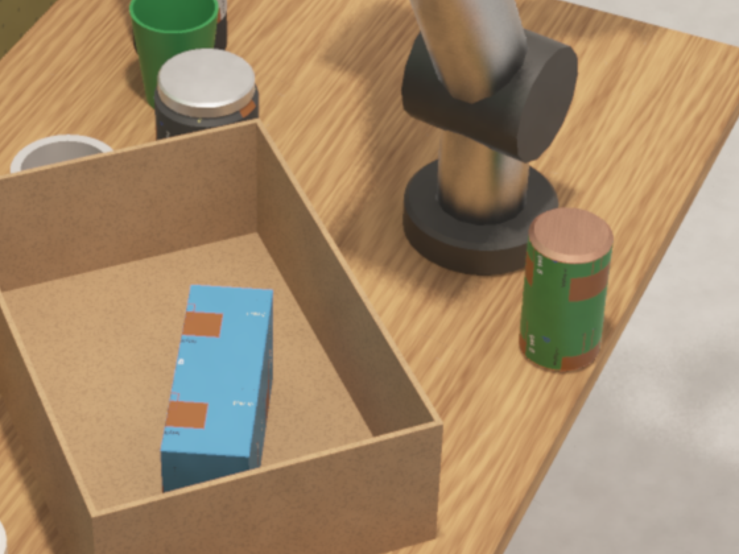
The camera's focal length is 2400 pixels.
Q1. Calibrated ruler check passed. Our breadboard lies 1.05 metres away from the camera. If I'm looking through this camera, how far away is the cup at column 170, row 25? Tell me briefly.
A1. Roughly 2.17 metres from the viewpoint.

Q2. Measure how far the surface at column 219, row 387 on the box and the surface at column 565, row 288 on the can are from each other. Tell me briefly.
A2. 0.29 metres or so.

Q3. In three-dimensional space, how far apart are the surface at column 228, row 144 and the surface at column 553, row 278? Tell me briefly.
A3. 0.3 metres

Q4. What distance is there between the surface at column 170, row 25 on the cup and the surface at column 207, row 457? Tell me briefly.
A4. roughly 0.59 metres

